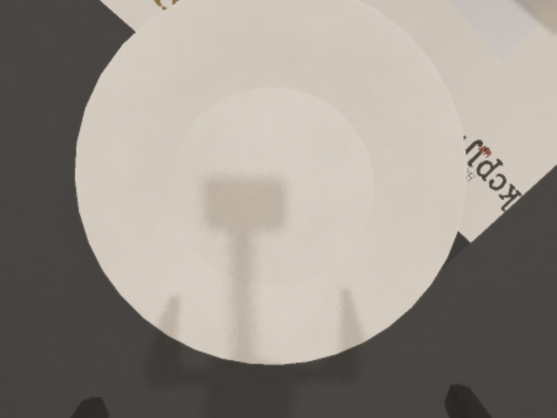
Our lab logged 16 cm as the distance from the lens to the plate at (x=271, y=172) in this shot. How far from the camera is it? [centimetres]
16 cm

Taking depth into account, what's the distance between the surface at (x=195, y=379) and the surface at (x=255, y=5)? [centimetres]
Approximately 18 cm

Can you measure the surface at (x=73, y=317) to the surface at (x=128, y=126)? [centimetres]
Approximately 10.6 cm

